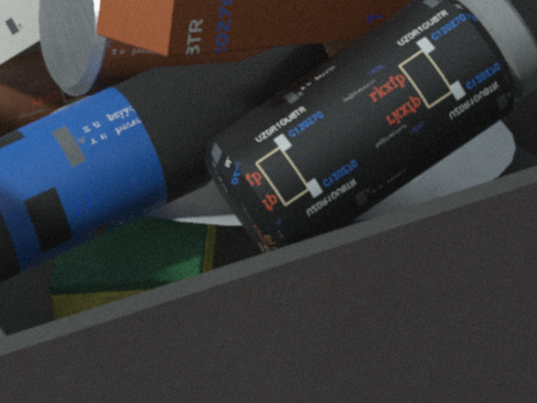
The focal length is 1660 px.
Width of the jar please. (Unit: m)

0.063

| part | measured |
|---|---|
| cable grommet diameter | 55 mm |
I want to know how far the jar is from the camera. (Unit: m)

0.696

